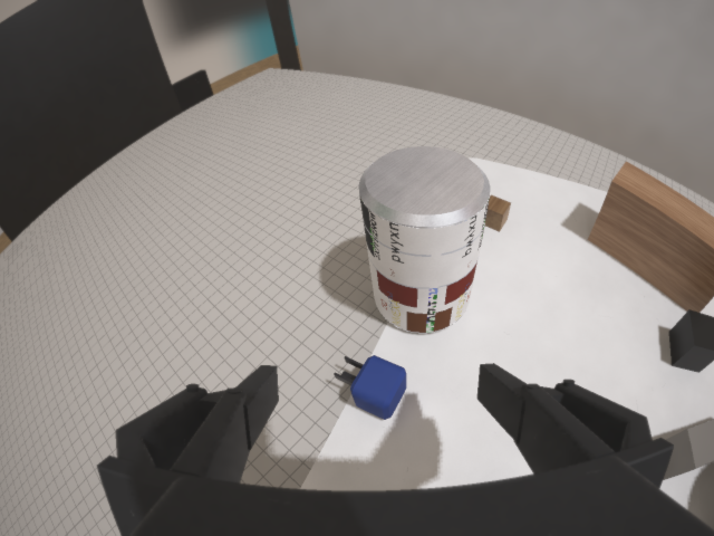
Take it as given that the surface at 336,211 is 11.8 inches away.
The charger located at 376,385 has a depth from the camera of 6.6 inches.
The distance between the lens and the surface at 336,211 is 11.8 inches.
